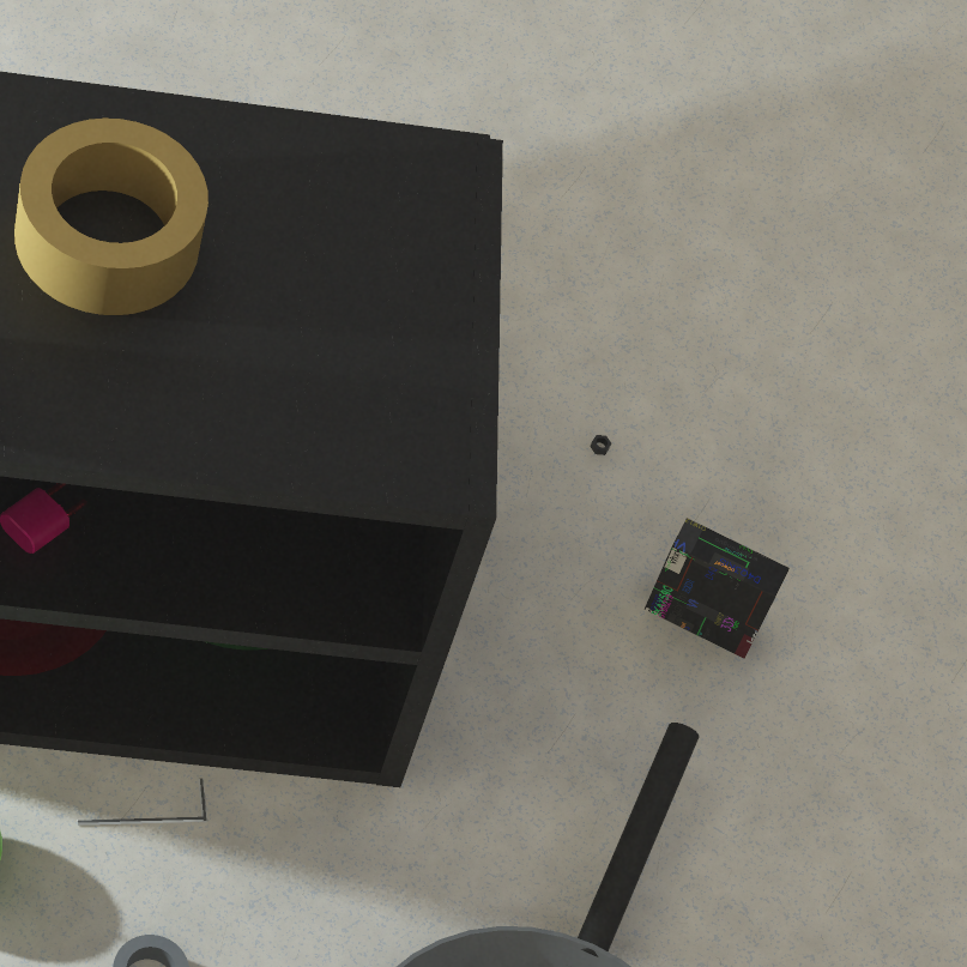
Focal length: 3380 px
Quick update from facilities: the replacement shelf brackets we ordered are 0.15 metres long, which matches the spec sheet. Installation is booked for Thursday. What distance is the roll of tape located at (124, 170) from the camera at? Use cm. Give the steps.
Real span ≈ 11.1 cm
Edges: (18, 200), (202, 233)
Span in pixels = √((202 − 18)² + (233 − 200)²) = 187 px
Depth = focal length × real span ÷ span in pixels = 3380 × 11.1 ÷ 187 = 200.6 cm
